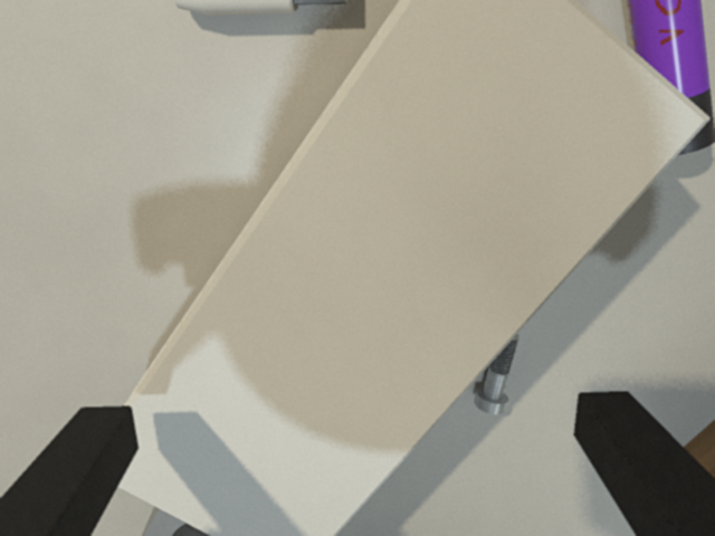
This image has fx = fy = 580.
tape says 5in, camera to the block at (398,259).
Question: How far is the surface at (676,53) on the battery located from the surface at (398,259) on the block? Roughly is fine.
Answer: 4in.

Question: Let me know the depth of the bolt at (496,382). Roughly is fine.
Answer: 7in.

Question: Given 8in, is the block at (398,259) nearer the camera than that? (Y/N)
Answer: Y.

